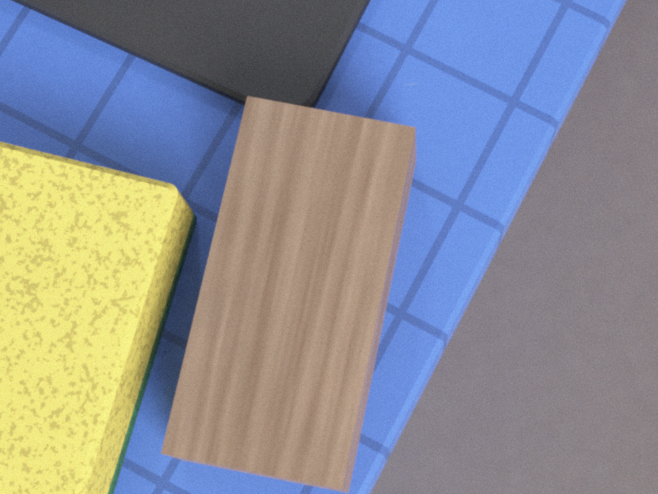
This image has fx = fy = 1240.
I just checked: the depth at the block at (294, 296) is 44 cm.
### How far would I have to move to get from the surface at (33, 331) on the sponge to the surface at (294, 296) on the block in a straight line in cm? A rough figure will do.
It comes to 9 cm.

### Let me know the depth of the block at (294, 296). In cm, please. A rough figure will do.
The depth is 44 cm.

